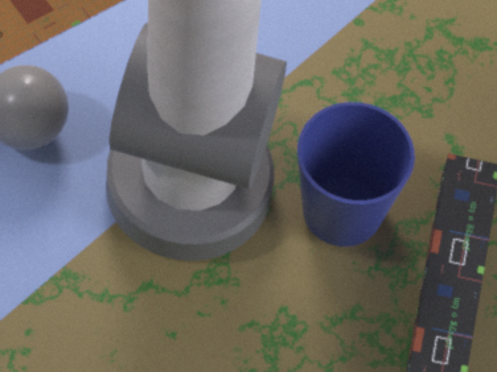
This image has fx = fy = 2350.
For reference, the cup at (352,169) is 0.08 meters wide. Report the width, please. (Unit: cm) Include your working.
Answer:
Actual size ≈ 8.0 cm (given)
Answer: 8.0 cm
